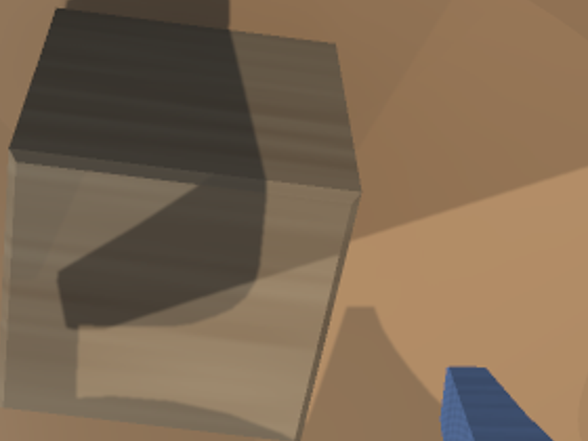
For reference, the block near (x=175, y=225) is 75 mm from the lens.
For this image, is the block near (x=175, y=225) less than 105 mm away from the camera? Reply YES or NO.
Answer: YES
